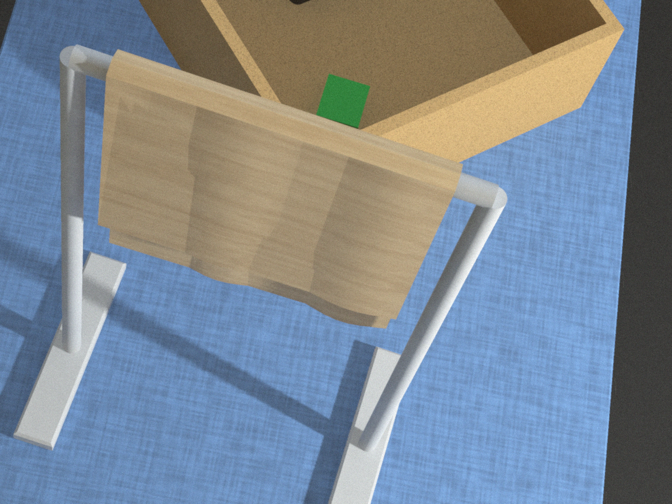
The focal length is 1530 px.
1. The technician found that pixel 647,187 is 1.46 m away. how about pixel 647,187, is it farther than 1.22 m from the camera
yes
